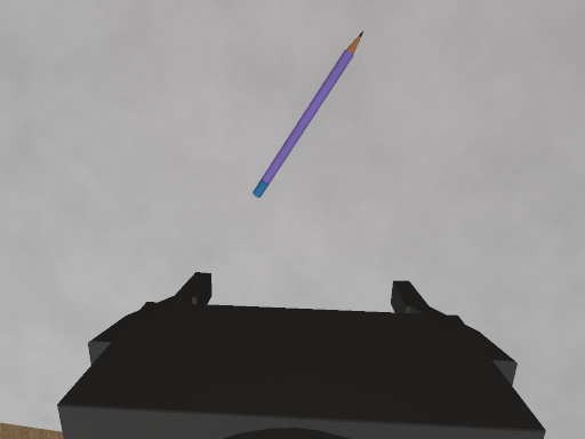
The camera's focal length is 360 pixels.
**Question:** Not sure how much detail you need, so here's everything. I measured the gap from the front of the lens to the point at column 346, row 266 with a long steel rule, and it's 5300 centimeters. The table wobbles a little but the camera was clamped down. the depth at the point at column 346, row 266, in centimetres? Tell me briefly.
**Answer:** It looks closer to 30.5 centimeters, so I'd double-check that 5300 centimeters.

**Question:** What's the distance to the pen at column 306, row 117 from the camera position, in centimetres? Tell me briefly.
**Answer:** It's roughly 26.5 centimeters from the lens.

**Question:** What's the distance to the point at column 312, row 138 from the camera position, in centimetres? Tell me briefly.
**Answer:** Maybe 27.6 centimeters.

